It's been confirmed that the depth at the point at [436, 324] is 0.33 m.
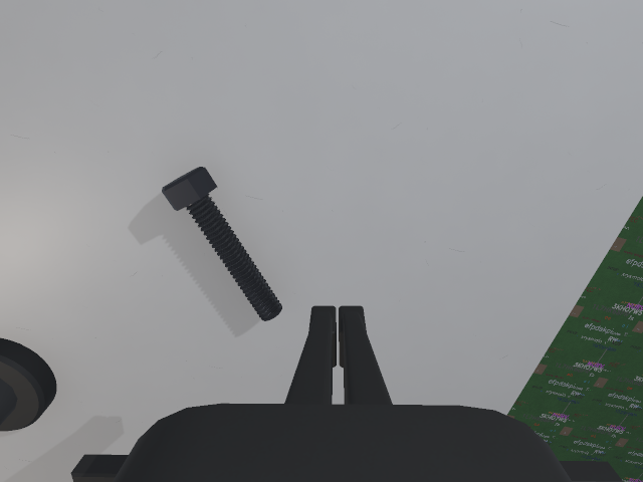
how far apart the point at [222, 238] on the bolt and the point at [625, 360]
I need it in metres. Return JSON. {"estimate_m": 1.67}
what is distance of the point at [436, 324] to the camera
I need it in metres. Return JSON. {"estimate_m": 0.33}
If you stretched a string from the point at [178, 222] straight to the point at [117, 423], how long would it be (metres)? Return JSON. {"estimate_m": 0.223}
